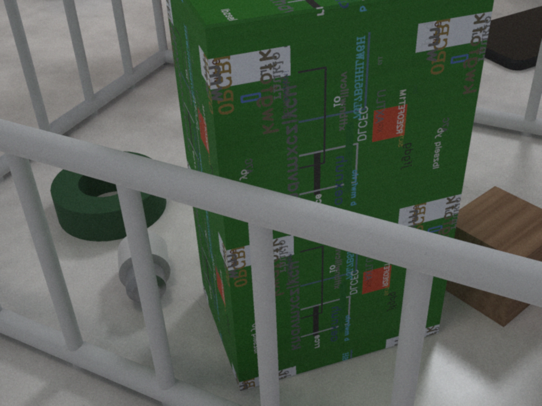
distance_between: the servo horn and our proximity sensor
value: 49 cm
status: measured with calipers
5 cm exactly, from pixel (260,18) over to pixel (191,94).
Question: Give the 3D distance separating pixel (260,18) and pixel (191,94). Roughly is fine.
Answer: 5 cm

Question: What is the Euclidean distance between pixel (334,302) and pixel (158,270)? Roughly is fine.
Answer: 9 cm

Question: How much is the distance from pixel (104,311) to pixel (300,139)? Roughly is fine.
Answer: 15 cm

